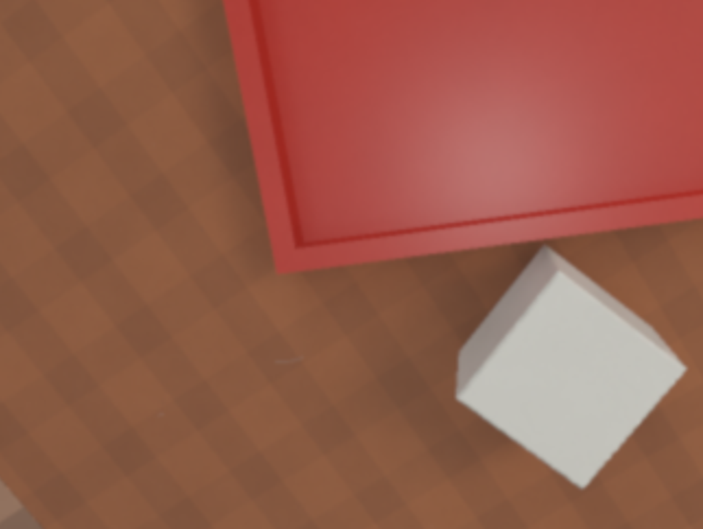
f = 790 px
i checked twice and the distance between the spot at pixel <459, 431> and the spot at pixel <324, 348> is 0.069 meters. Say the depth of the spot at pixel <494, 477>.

0.34 meters

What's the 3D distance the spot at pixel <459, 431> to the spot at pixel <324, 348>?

0.069 meters

